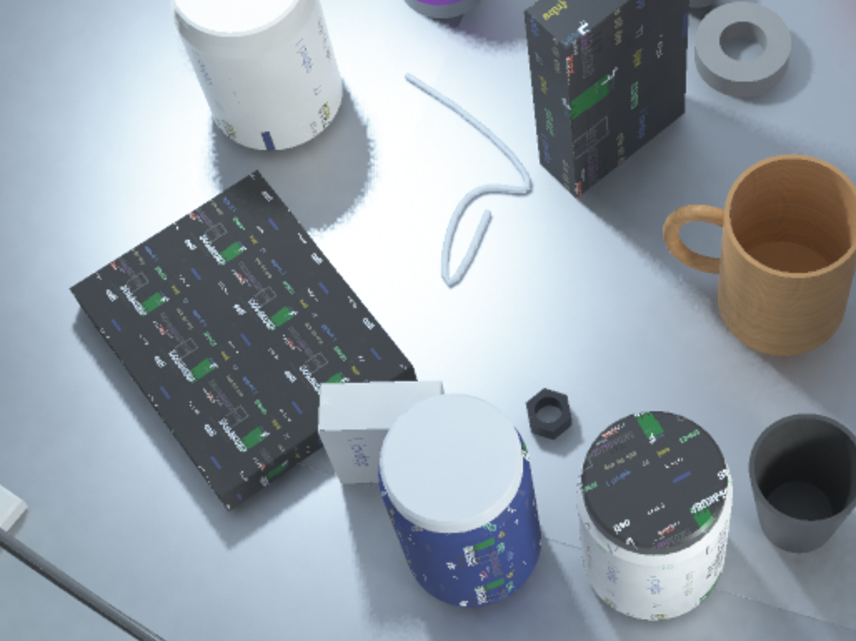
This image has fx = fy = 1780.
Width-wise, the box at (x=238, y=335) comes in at 13.6 cm.
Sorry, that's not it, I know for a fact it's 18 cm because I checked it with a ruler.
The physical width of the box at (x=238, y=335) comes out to 18 cm.
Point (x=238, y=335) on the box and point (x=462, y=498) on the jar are 32.2 cm apart.
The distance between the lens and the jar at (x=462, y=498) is 121.3 cm.
